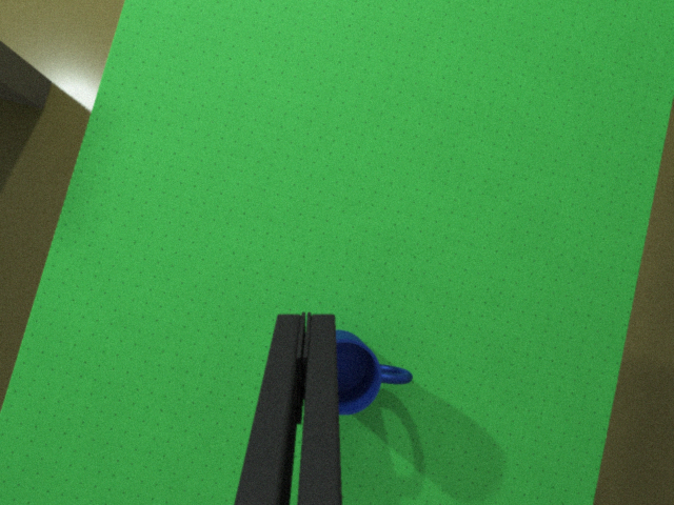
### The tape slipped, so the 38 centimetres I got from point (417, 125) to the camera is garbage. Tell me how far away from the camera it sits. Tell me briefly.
Approximately 52.9 centimetres.

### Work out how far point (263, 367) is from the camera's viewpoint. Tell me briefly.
I'd say 50.1 centimetres.

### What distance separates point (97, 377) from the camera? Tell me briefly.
Its depth is about 48.8 centimetres.

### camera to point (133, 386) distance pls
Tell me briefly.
The camera is 49 centimetres from point (133, 386).

